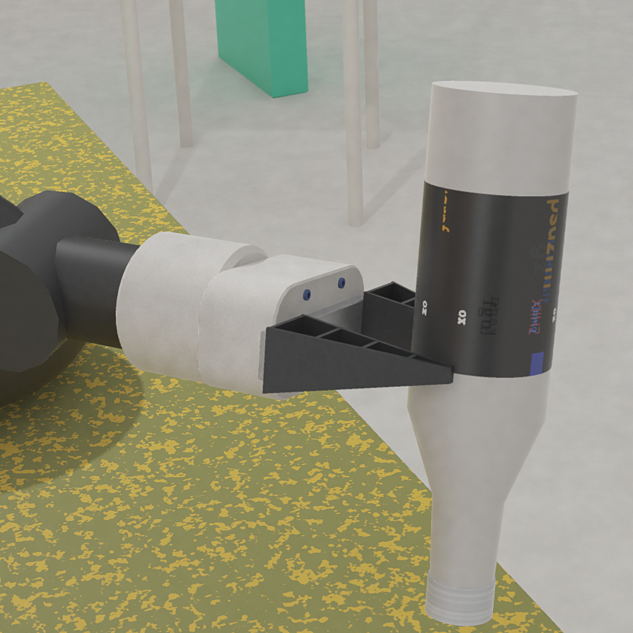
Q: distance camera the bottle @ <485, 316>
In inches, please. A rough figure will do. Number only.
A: 25
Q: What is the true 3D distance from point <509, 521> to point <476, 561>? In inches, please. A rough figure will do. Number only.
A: 52
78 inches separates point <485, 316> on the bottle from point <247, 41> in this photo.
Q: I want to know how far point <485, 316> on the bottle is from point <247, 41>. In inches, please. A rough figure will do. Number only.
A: 78
